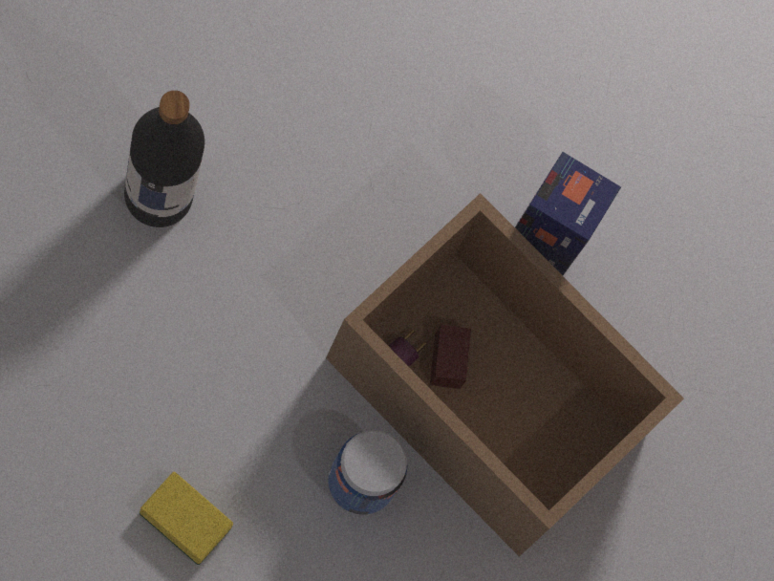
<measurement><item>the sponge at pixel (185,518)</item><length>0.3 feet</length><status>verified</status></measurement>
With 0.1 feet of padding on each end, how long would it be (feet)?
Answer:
0.5 feet
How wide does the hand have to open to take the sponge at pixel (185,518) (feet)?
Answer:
0.2 feet
